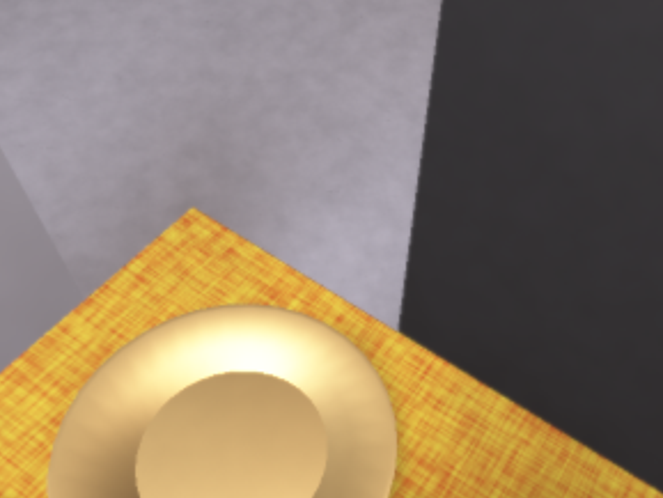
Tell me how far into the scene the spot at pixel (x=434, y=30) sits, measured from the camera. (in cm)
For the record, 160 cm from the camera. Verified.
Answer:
160 centimetres
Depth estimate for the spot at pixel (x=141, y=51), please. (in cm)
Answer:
about 154.1 centimetres
